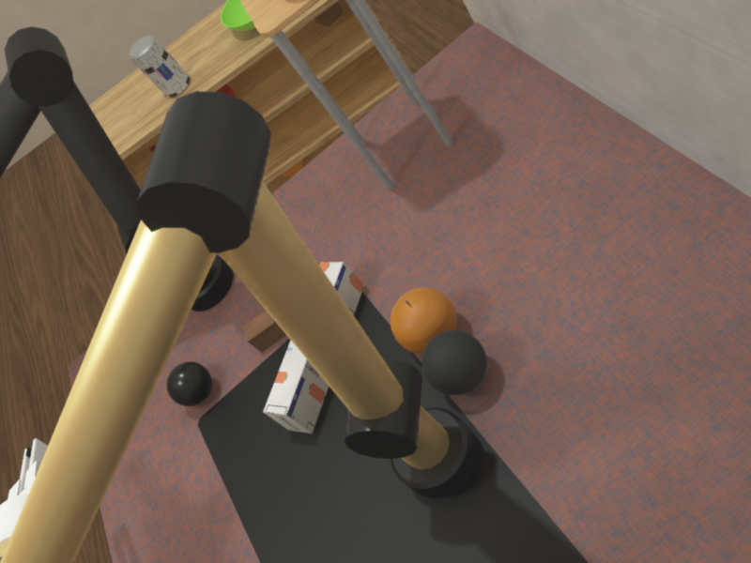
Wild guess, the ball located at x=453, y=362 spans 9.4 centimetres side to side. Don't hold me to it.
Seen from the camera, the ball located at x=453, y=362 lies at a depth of 77.5 centimetres.
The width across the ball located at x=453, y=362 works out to 6.5 centimetres.
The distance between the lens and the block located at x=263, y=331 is 97.9 centimetres.
